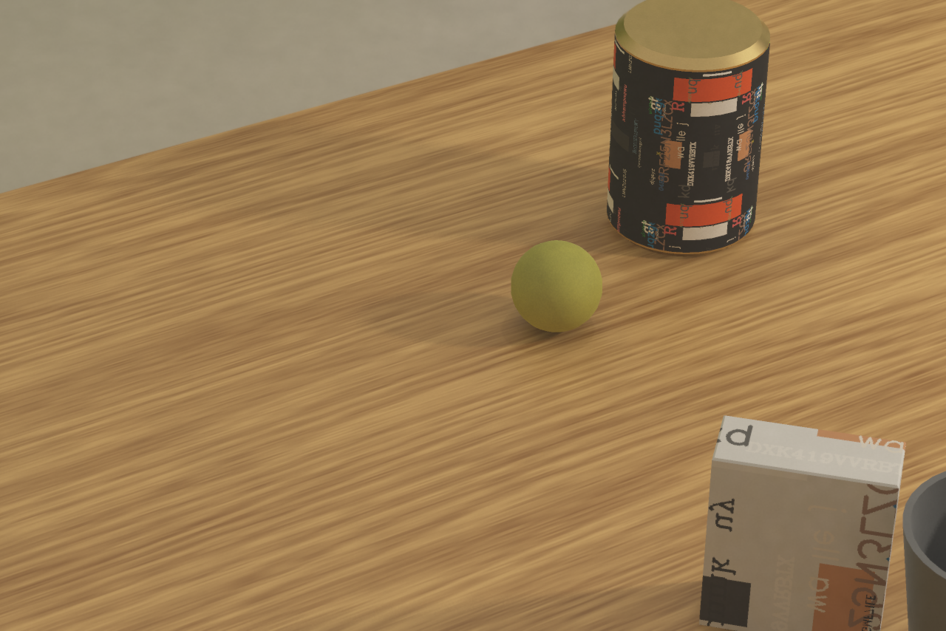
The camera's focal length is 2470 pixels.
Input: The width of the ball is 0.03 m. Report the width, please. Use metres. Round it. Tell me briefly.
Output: 0.03 m wide.
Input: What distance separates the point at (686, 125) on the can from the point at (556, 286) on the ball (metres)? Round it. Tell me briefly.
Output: It comes to 0.08 m.
